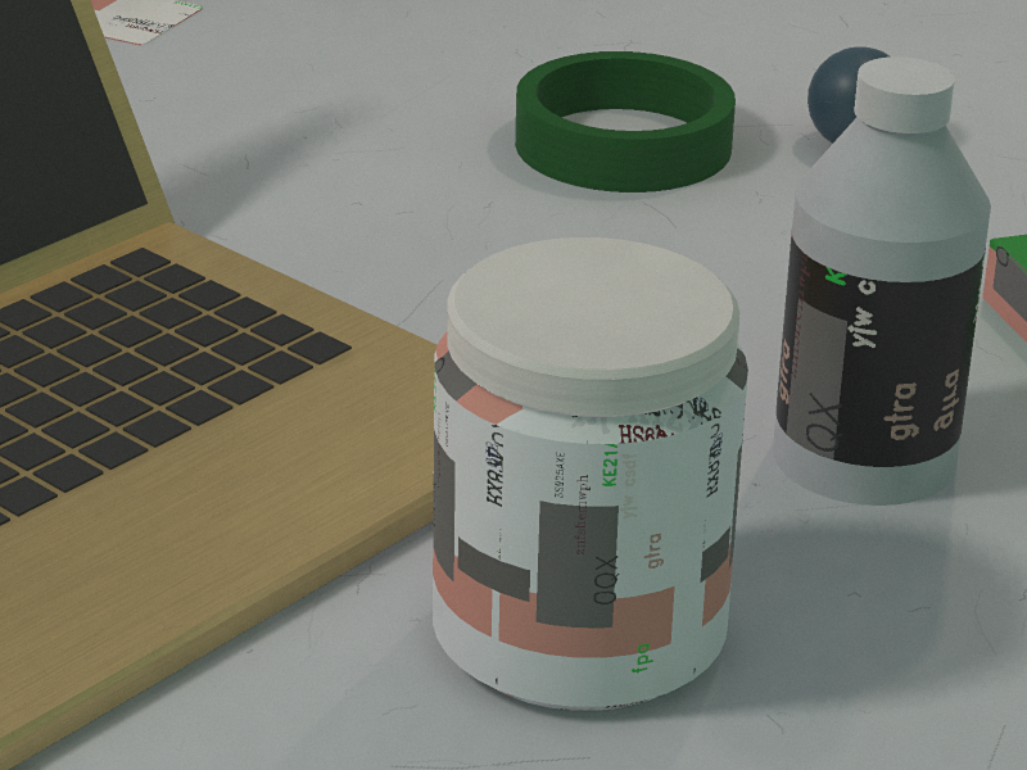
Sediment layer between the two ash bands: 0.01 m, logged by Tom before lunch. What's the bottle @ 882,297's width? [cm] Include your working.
Distance ≈ 80.0 cm
Edges: (788, 268), (979, 292)
Apparent size = √((979 - 788)² + (292 - 268)²) = 193 px
Focal length ≈ 2490 px
True size = distance · apparent size / focal length = 80.0 · 193 / 2490 = 6.2 cm
